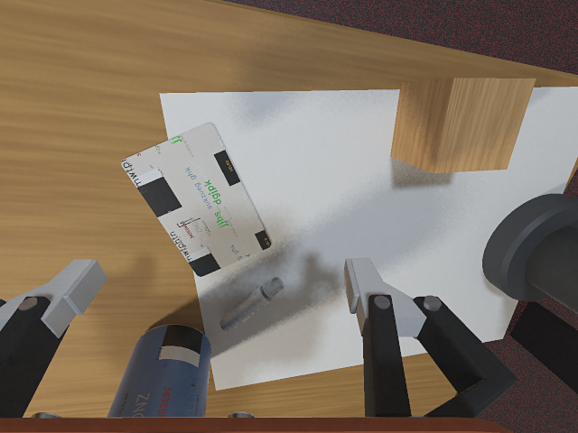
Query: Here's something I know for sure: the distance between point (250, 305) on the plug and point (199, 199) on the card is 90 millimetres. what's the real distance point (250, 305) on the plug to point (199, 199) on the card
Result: 90 millimetres
